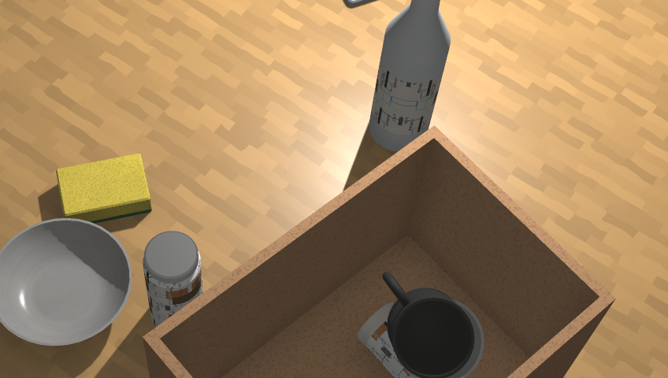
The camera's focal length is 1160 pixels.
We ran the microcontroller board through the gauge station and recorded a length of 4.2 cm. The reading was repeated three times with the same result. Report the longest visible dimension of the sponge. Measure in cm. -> ~10.2 cm
